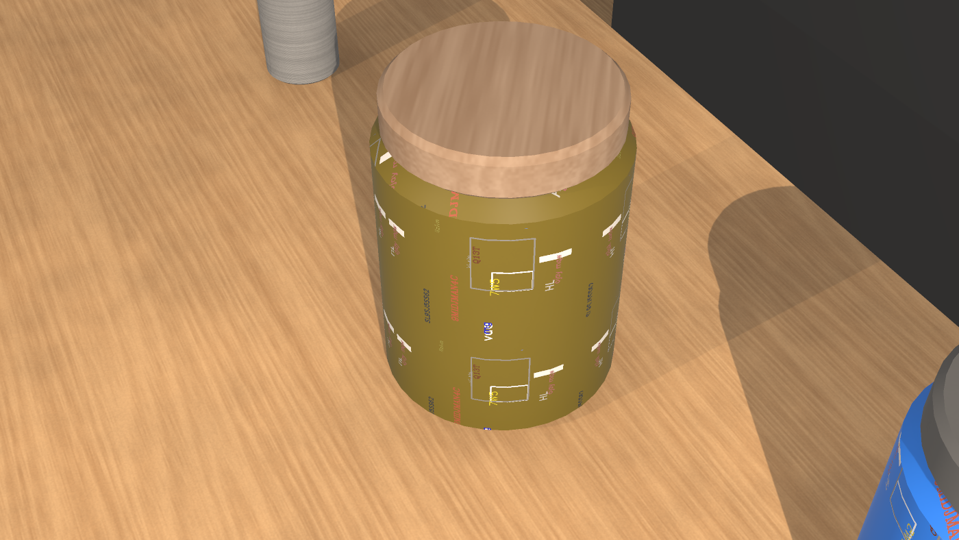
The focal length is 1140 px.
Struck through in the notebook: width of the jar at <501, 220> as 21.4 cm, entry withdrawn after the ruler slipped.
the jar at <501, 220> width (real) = 8 cm
